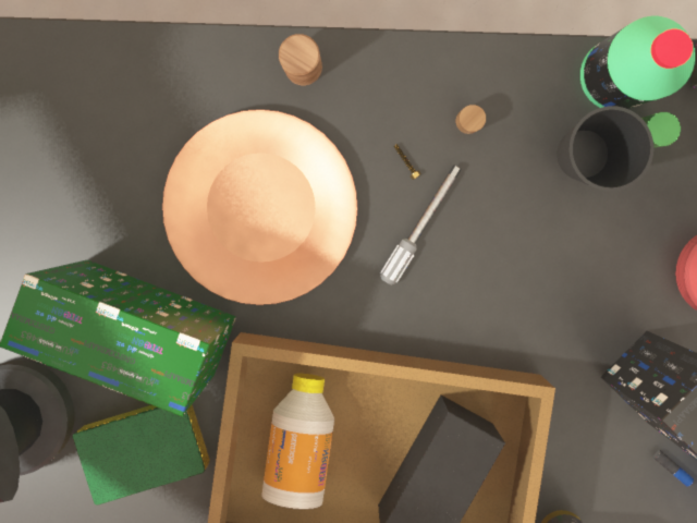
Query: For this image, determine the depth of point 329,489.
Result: About 41.6 in.
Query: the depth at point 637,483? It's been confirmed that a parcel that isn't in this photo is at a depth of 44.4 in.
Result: About 41.7 in.
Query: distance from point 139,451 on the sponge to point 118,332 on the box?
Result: About 8.3 in.
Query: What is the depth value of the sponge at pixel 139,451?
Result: About 40.1 in.
